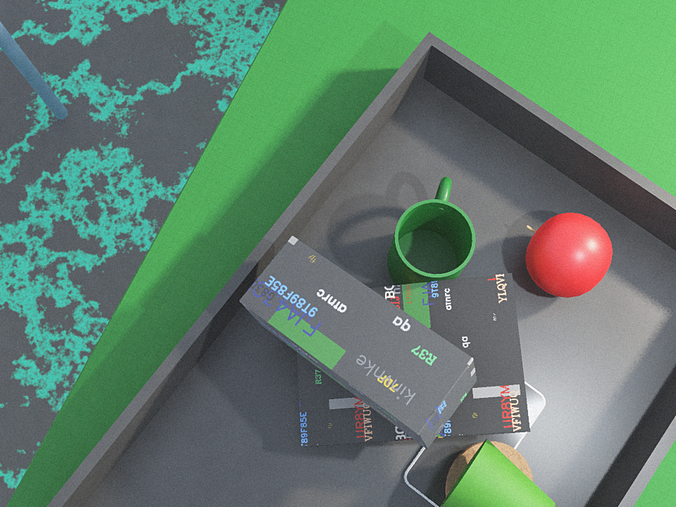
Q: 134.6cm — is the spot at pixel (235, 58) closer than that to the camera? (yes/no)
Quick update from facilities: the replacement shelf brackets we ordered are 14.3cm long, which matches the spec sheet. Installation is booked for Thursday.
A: no
